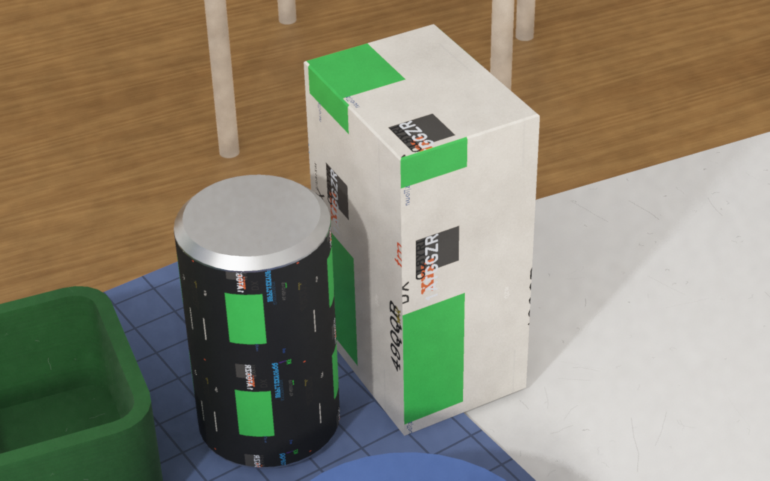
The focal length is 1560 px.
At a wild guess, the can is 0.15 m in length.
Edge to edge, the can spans 0.06 m.
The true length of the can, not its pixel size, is 0.13 m.
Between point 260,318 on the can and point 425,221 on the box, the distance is 0.08 m.
